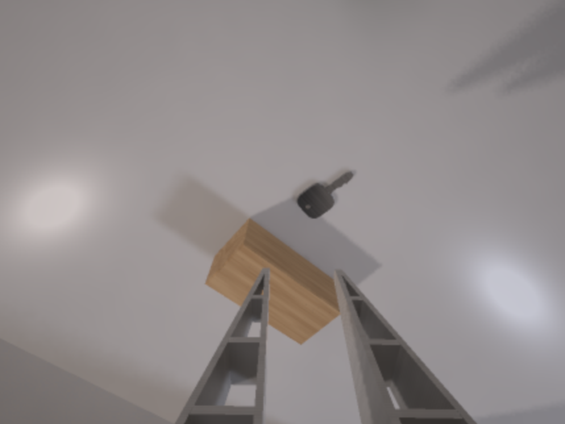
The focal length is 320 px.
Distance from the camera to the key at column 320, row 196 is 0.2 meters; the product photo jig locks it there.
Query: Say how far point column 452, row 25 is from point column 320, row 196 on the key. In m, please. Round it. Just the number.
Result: 0.11
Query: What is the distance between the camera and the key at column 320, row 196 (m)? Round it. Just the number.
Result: 0.2
